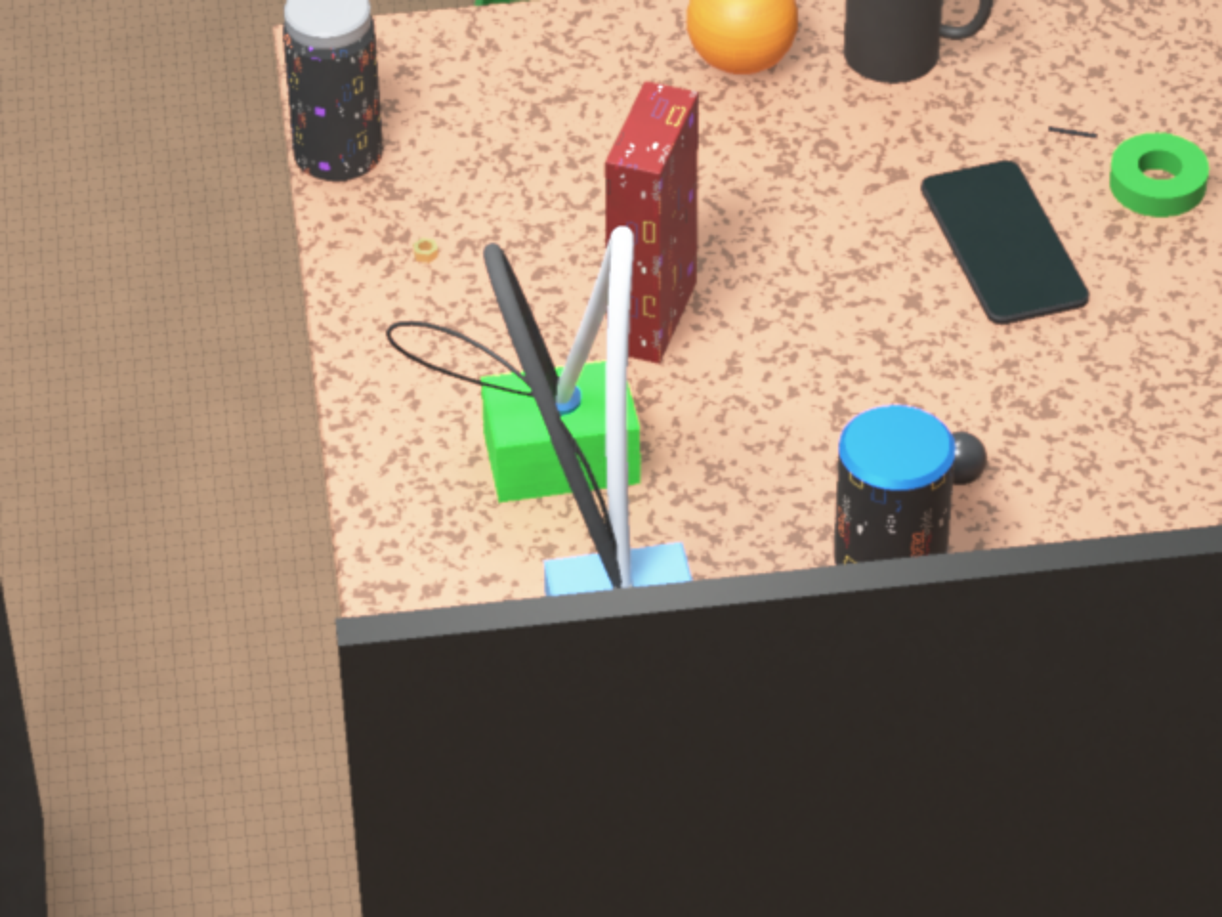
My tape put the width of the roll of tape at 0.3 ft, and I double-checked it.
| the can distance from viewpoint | 10.8 ft |
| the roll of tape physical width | 0.3 ft |
